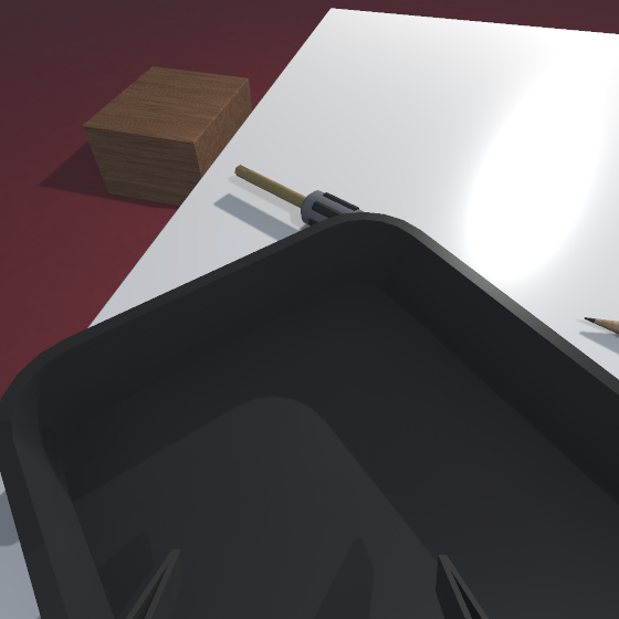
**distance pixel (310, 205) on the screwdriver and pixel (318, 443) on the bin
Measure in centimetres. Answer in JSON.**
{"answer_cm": 15.5}

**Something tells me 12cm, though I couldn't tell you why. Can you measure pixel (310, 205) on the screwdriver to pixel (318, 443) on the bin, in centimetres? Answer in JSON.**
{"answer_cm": 15.5}

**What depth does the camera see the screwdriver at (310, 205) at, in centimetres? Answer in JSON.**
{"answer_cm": 30.4}

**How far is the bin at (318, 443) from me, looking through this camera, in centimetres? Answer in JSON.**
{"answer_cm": 21.8}

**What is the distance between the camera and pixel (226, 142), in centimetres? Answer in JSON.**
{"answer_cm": 186.6}

